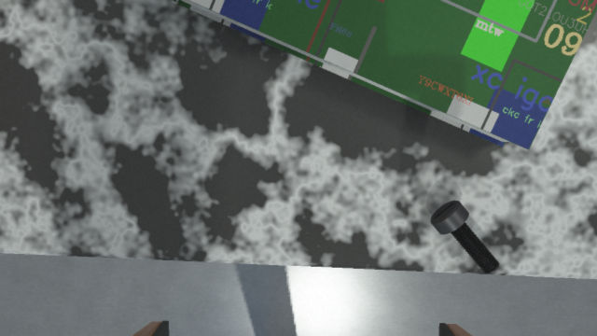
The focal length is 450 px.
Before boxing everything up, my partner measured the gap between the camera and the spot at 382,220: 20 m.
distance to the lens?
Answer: I think there's been a mix-up: it looks like 20 cm, not 20 m.
